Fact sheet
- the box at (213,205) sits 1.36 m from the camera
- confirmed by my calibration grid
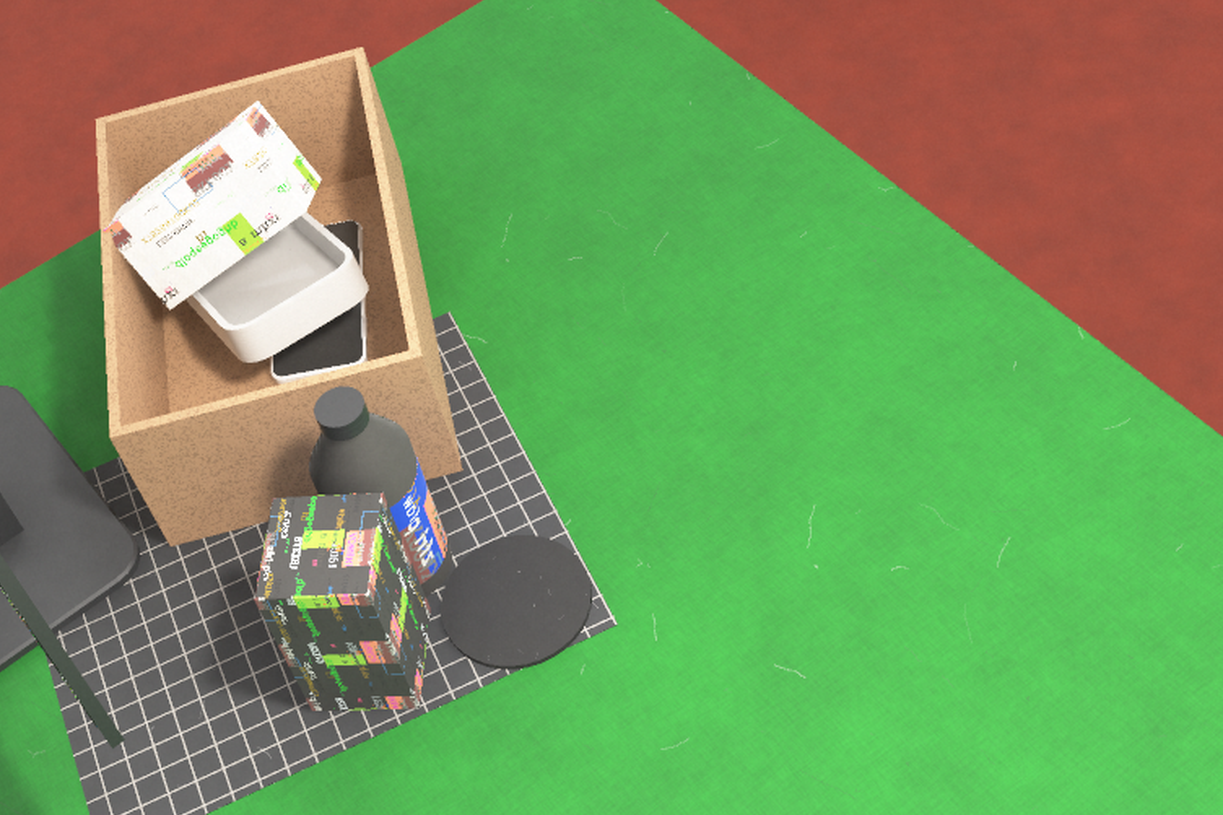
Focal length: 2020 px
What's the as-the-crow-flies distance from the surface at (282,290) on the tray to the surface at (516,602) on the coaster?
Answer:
Measured point to point, the surface at (282,290) on the tray and the surface at (516,602) on the coaster are 0.3 m apart.
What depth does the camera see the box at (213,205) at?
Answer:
The z-distance from the camera to the box at (213,205) is 1.36 m.
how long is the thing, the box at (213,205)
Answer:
The overall length of the box at (213,205) works out to 0.14 m.
